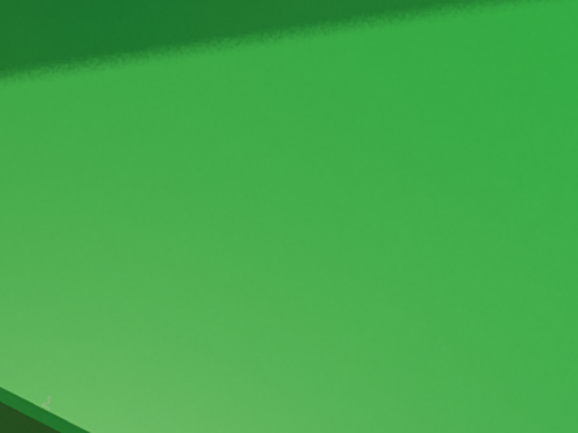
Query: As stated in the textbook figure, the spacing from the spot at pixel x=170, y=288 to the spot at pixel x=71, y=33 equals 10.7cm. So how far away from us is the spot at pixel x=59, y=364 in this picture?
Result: 106.2cm
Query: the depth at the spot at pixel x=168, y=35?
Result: 115.1cm
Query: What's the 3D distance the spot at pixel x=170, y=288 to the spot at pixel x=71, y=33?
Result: 10.7cm
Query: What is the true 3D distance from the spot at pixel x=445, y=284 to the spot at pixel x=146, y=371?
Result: 9cm
